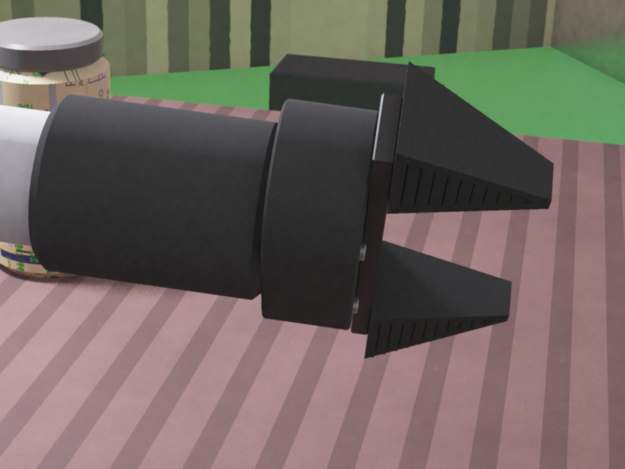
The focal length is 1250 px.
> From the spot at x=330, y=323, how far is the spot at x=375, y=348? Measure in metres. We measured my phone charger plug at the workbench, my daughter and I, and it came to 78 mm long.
It comes to 0.039 m.
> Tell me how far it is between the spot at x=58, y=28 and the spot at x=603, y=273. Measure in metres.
~0.357 m
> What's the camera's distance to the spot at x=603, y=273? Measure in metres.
About 0.765 m.
